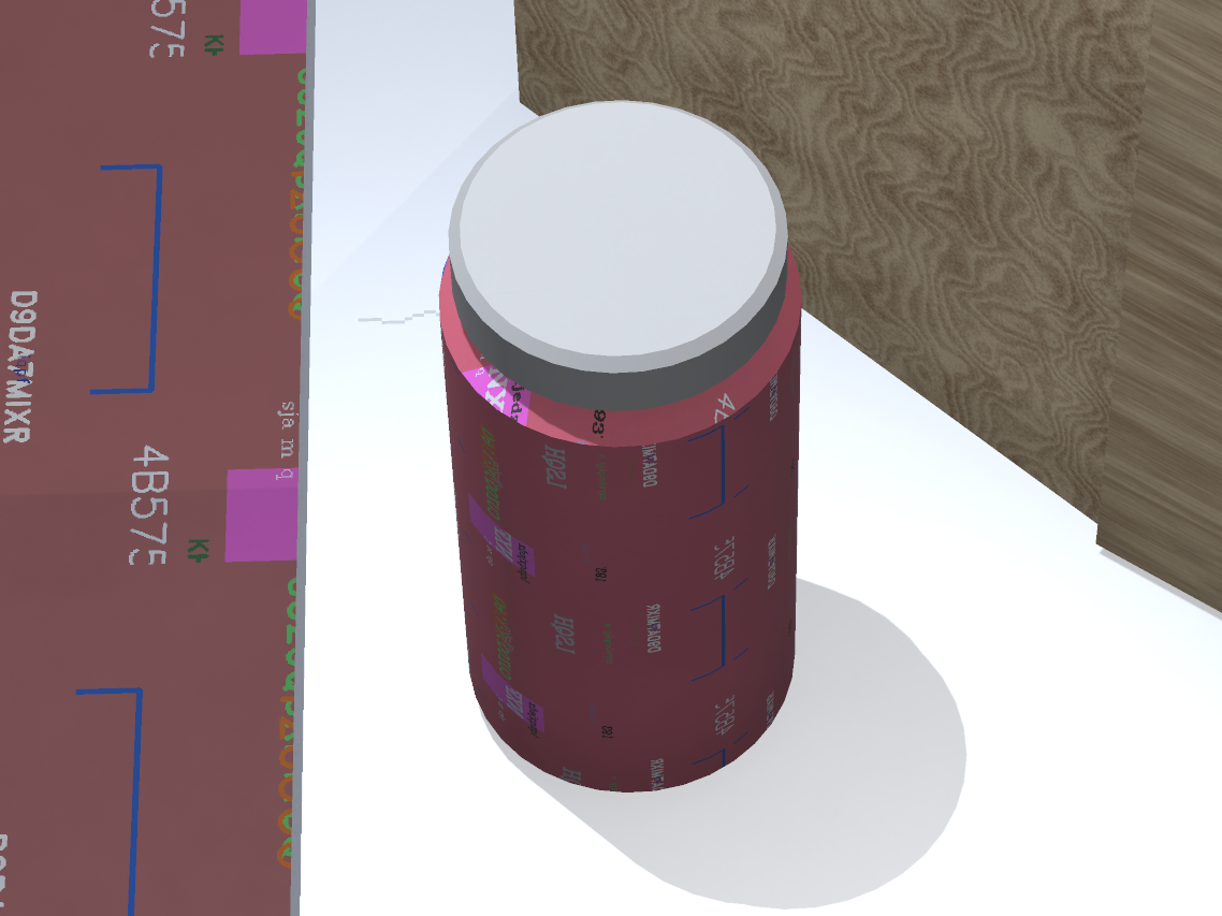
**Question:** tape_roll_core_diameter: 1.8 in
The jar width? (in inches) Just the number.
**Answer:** 2.4

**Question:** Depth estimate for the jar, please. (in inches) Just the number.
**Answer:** 33.1

